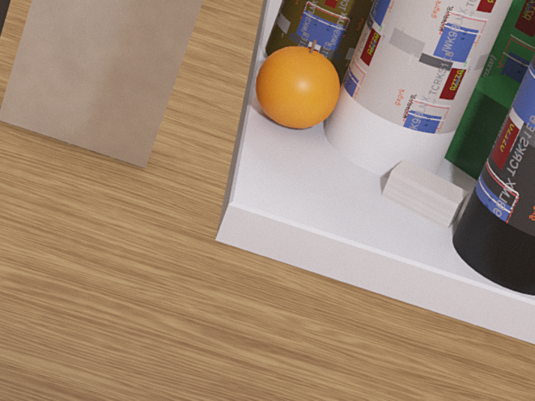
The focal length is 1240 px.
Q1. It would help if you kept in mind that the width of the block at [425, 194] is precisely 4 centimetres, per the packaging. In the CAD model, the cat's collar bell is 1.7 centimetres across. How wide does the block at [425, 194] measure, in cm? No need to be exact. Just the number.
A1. 4

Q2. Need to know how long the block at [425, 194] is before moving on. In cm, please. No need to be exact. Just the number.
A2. 7

